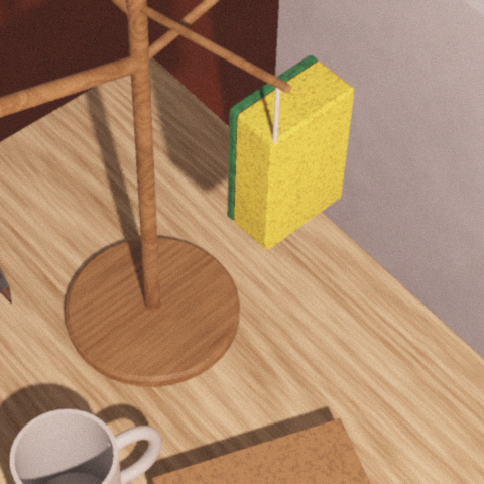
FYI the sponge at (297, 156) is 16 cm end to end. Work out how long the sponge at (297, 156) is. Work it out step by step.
Actual size: about 16.0 cm (your figure)
No estimate is needed, so the answer is 16.0 cm.
